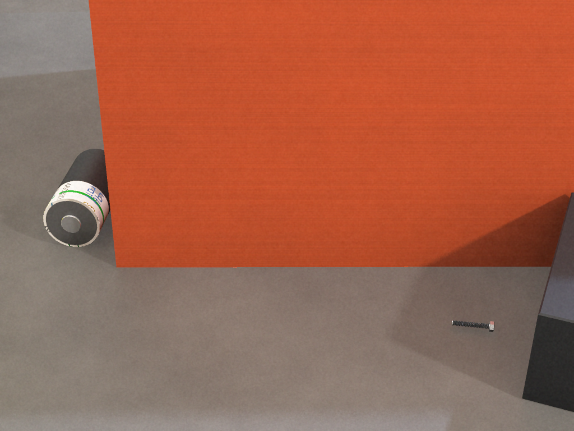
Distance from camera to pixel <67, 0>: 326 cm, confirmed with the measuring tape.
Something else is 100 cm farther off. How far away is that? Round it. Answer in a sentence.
Going by the figure you gave, it's 426 cm.

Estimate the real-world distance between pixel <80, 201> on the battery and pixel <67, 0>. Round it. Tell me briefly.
Straight line: 296 cm.

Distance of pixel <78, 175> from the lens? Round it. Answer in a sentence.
The depth is 49 cm.

